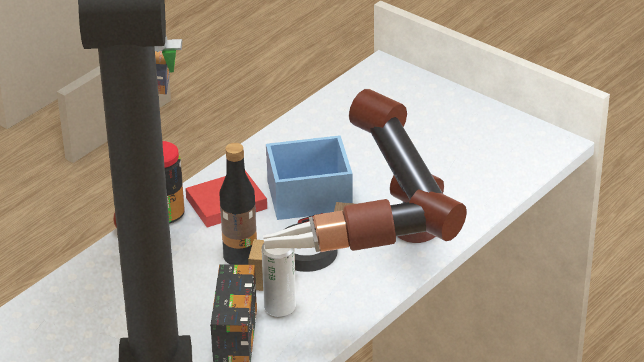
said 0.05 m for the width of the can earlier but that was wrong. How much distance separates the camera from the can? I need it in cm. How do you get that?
True size ~ 5.2 cm
Opposite edges: (263, 280), (295, 278)
Apparent size = sqrt((295 - 263)**2 + (280 - 278)**2) = 32 px
Focal length ~ 1710 px
Distance = focal length * true size / apparent size = 1710 * 5.2 / 32 = 277.9 cm
